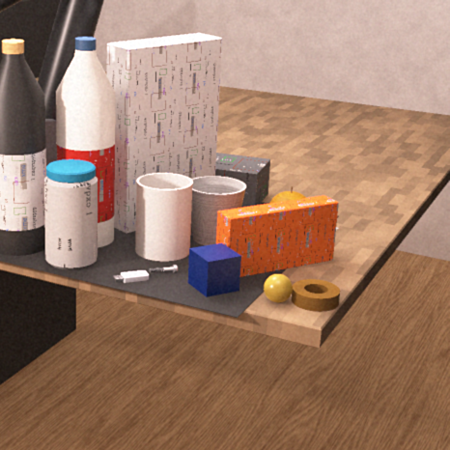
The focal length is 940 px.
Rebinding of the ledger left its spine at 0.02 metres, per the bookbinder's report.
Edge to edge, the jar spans 0.07 metres.
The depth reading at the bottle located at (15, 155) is 1.35 metres.
